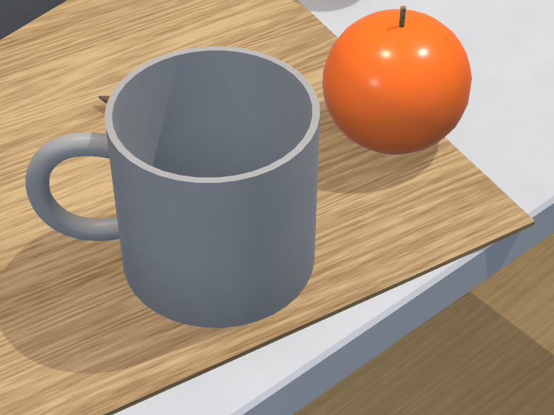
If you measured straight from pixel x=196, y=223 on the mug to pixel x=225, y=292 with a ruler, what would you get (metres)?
0.041

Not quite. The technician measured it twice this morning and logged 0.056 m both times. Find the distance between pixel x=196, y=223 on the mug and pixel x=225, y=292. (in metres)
0.056

